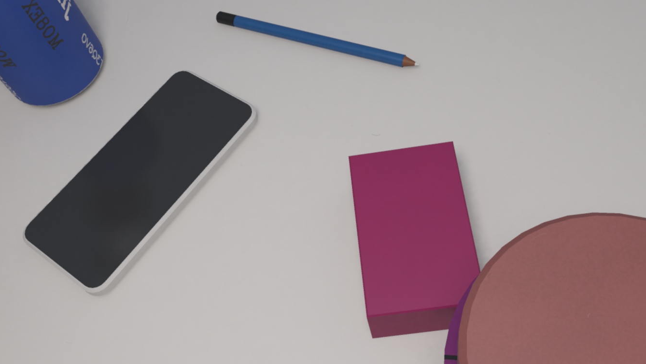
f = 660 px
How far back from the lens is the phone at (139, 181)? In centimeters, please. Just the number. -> 38.4
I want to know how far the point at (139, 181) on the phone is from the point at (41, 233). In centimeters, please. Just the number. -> 6.1
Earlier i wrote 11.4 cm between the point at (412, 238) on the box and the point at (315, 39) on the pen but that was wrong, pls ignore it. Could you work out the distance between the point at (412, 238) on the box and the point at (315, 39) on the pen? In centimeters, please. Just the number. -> 16.4
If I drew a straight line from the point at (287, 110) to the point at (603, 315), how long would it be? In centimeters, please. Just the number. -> 26.8
